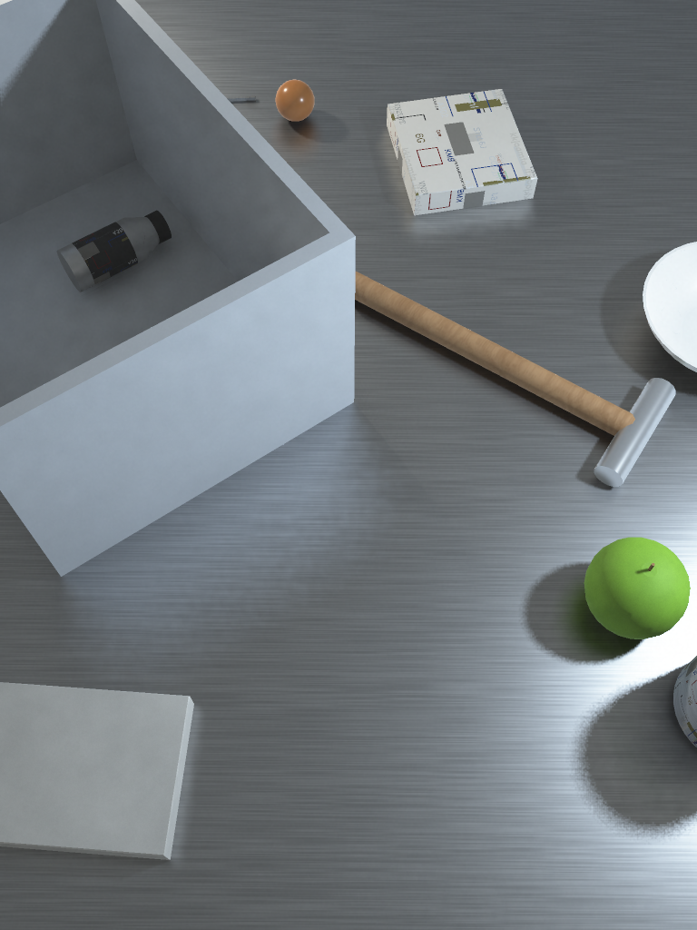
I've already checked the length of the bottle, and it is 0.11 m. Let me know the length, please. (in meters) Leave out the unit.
0.11
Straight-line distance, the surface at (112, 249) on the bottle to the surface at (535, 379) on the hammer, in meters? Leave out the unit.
0.427
